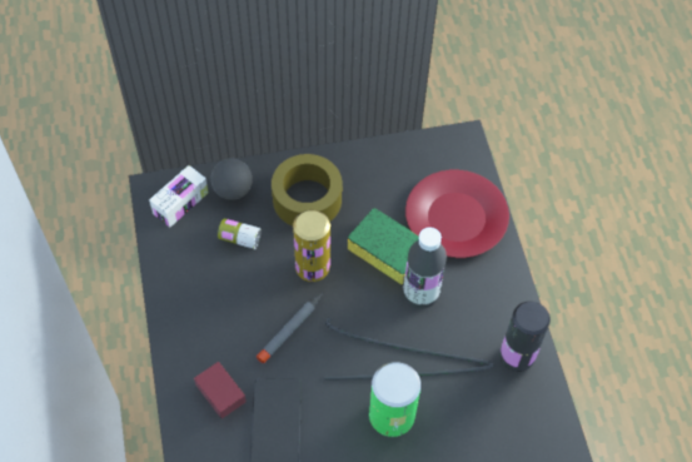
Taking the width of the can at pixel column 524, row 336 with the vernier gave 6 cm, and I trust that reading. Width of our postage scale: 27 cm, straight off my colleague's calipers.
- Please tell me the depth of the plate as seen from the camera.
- The camera is 205 cm from the plate.
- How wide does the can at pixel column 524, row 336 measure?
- 6 cm wide.
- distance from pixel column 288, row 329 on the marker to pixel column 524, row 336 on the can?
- I get 43 cm.
